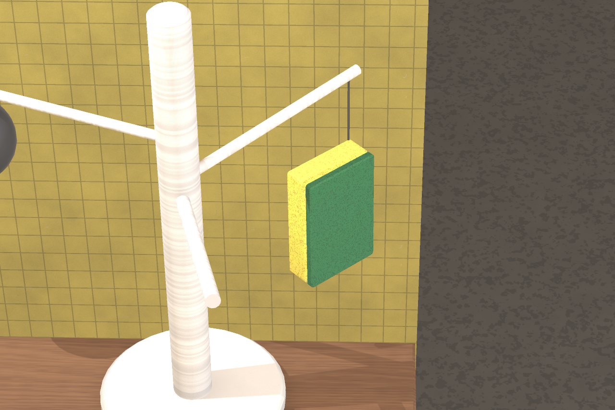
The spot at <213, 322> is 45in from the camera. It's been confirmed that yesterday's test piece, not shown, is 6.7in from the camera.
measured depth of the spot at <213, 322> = 45in
